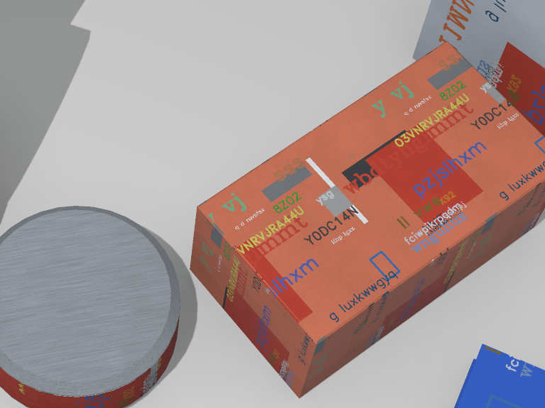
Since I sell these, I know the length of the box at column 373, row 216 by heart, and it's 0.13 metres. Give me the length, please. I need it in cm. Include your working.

True span = 13.0 cm (your figure)
So the length is 13.0 cm.
